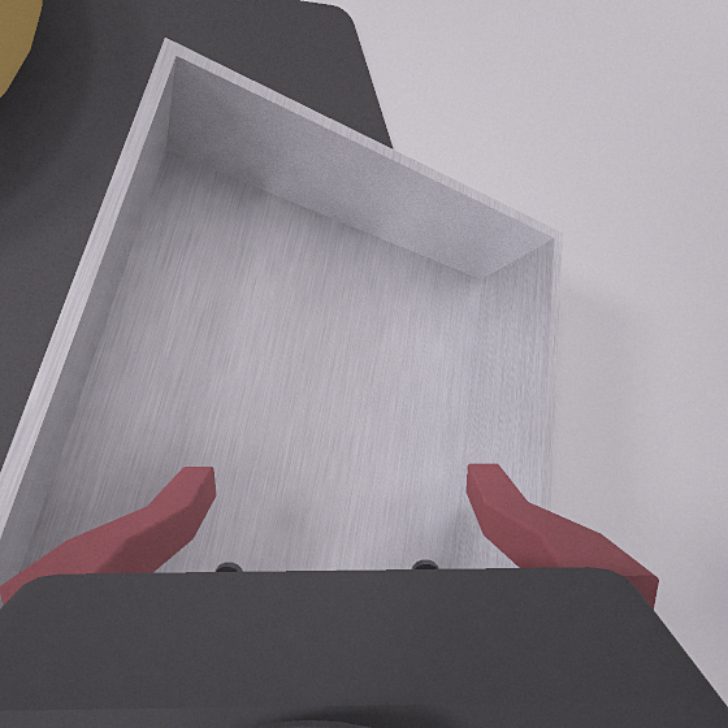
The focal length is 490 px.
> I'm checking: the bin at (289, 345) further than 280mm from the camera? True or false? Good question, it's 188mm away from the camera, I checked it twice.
False.
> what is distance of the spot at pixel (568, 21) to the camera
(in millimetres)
323mm.
